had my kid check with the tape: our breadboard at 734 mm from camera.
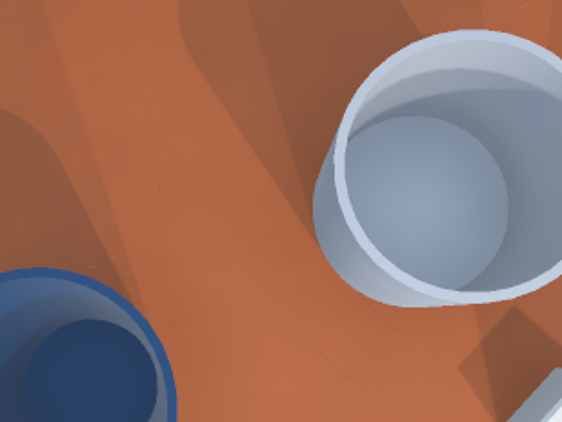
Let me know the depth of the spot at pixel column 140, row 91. approximately 346 mm
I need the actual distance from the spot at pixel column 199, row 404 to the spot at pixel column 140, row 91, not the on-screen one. approximately 129 mm
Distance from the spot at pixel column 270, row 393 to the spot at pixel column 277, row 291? approximately 40 mm
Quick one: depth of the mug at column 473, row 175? approximately 341 mm
